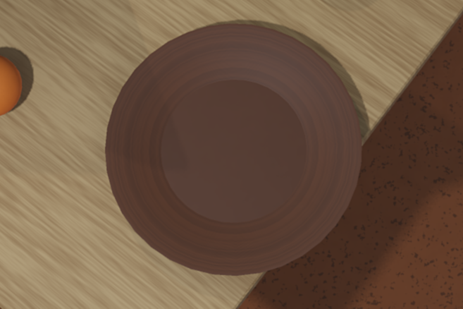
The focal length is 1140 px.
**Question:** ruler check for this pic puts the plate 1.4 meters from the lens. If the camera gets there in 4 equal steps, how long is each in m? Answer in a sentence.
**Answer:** That would be 0.35 meters.

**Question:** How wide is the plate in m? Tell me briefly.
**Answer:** 0.308 meters wide.

